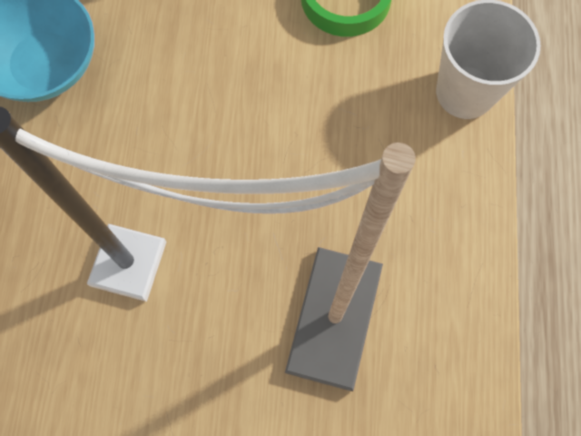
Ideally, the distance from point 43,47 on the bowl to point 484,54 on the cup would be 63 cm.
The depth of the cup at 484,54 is 67 cm.
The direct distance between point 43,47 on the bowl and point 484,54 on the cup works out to 43.2 cm.
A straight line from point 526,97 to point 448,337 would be 116.1 cm long.
